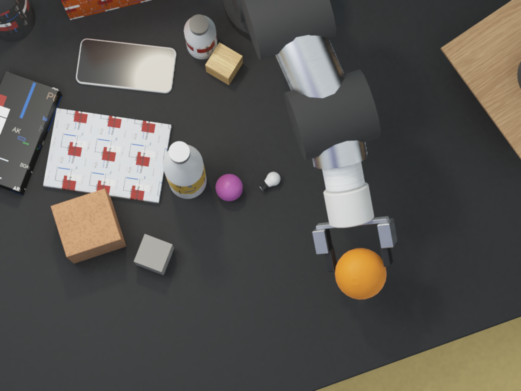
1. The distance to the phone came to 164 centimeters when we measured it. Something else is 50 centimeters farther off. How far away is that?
That comes to 214 centimeters.
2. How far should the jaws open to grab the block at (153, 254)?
4 centimeters wide.
